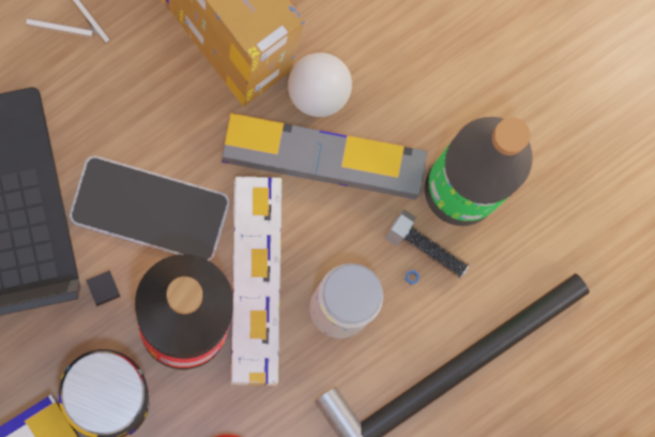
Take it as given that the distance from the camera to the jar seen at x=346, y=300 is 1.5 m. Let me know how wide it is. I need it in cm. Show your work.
Distance ≈ 150.0 cm (from the question)
Endpoints: (324, 278), (368, 322)
Size in pixels = √((368 - 324)² + (322 - 278)²) = 62 px
Focal length ≈ 1970 px
True size = distance × size in pixels / focal length = 150.0 × 62 / 1970 = 4.7 cm
